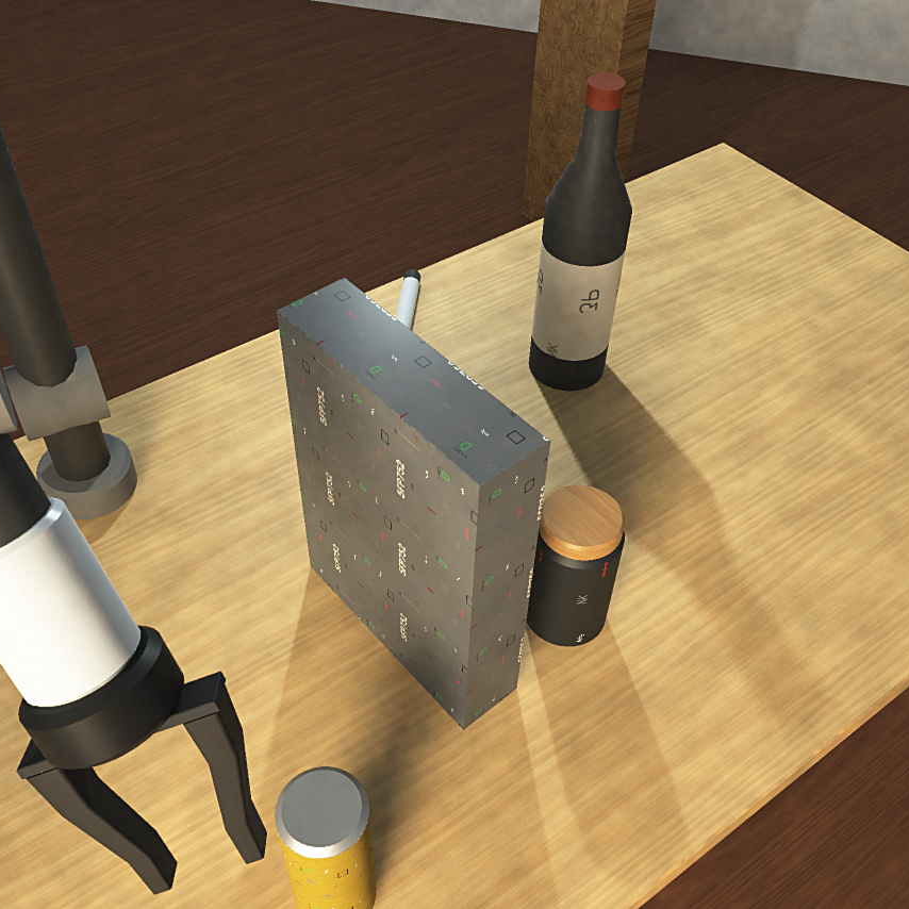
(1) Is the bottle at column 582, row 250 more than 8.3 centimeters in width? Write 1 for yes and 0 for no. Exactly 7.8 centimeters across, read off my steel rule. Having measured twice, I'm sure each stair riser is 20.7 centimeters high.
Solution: 0.
